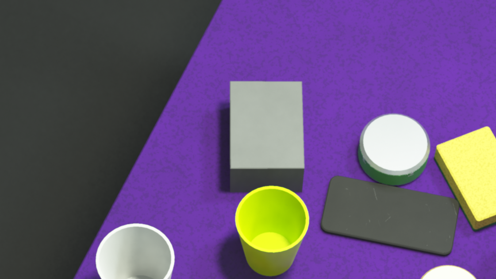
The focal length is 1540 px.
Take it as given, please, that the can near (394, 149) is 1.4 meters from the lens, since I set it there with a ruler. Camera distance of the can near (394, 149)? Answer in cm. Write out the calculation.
Depth ≈ 140.0 cm (as stated)
No estimate is needed, so the answer is 140.0 cm.
